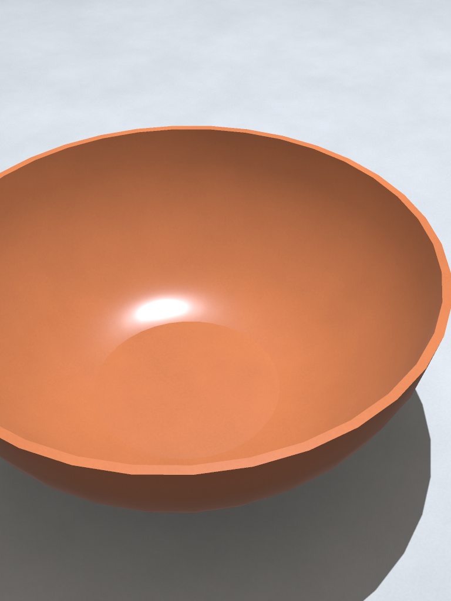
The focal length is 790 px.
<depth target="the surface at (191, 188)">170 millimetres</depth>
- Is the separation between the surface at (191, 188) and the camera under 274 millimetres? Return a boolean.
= True
